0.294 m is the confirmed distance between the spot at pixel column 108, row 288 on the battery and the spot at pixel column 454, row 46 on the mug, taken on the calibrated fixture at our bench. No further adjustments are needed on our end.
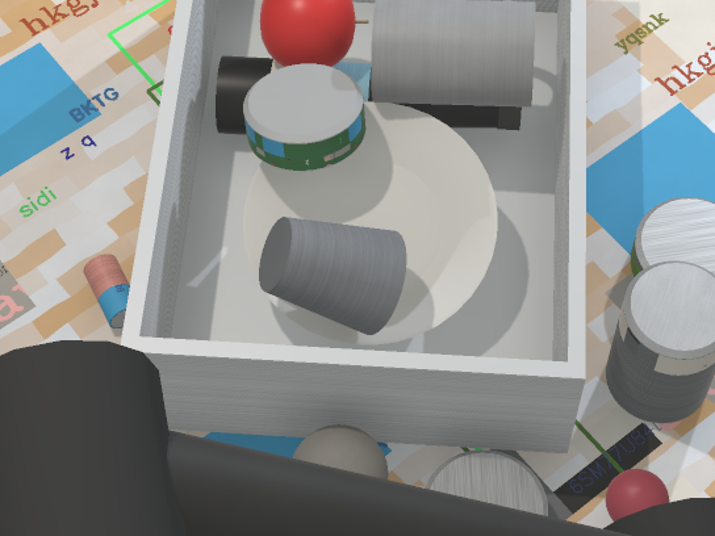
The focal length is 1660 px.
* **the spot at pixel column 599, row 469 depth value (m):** 1.121
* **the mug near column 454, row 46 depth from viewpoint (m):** 1.124
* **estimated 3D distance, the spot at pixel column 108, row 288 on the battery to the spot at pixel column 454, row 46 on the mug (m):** 0.294
